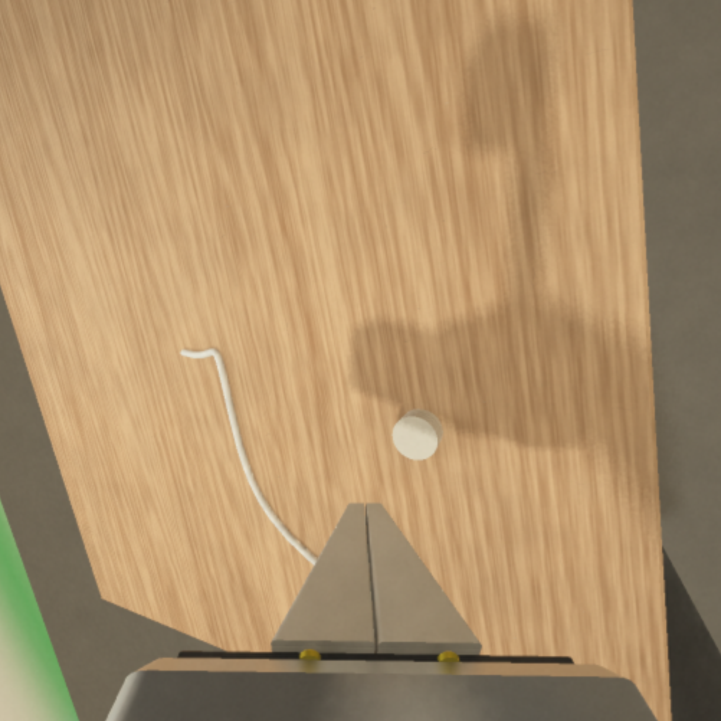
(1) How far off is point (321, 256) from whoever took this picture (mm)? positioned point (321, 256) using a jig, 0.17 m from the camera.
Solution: 170 mm
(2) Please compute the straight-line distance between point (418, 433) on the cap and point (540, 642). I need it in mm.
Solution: 114 mm
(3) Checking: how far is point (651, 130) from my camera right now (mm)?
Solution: 600 mm
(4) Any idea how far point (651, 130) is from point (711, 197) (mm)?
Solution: 145 mm
